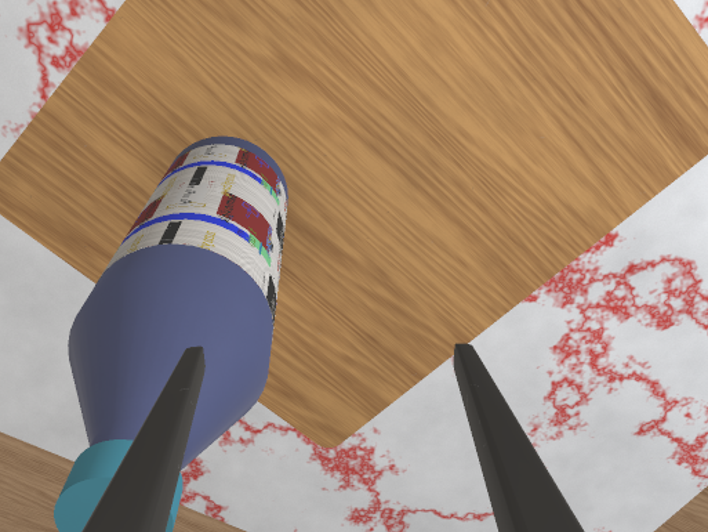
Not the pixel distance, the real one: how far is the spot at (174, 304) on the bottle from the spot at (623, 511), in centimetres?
Approximately 42.4 centimetres

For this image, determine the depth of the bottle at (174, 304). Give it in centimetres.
Approximately 20 centimetres

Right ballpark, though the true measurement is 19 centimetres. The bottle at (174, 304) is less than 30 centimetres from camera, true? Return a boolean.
True

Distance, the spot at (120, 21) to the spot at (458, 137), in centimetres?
Approximately 17.5 centimetres

